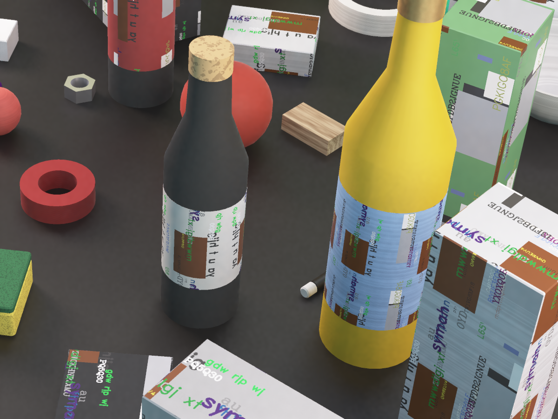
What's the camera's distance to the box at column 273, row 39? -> 1272 mm.
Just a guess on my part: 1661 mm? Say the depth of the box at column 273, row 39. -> 1272 mm.
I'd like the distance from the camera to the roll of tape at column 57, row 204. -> 1076 mm.
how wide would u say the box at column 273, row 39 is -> 89 mm.
